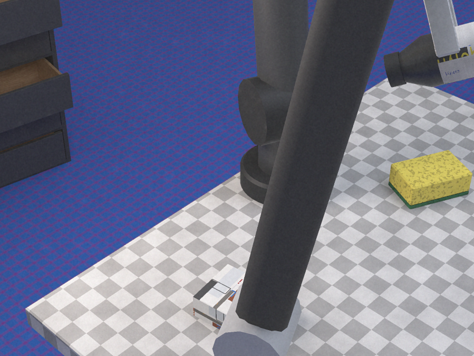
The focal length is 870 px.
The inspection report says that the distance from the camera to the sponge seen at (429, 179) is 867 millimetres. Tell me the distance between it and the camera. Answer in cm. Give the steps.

Depth ≈ 86.7 cm (from the question)
No estimate is needed, so the answer is 86.7 cm.
